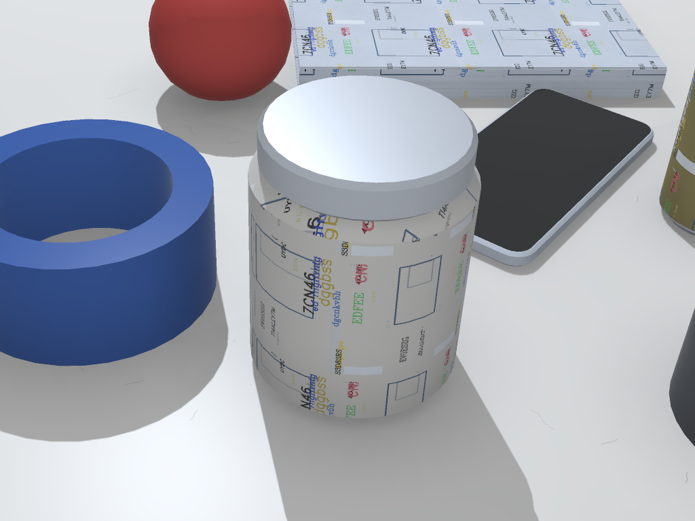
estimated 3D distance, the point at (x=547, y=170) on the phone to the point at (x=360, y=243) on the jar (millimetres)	214
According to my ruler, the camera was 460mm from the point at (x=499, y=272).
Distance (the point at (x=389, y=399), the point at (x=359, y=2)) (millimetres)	339
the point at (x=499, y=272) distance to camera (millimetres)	460
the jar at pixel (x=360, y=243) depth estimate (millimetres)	328
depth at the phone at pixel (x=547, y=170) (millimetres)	514
